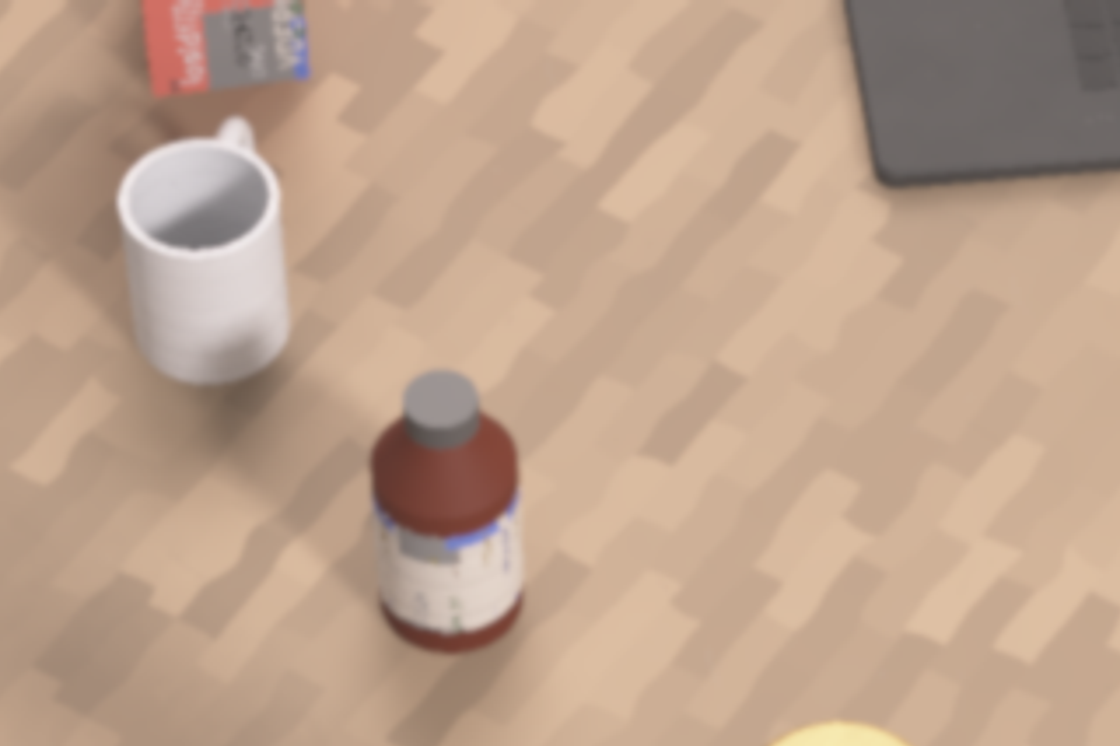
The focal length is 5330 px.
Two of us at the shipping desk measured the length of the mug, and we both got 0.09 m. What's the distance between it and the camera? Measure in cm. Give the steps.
Real span = 9.0 cm (as stated)
Edges: (191, 143), (221, 379)
Apparent span = √((221 - 191)² + (379 - 143)²) = 238 px
Depth = focal length × real span / apparent span = 5330 × 9.0 / 238 = 201.6 cm
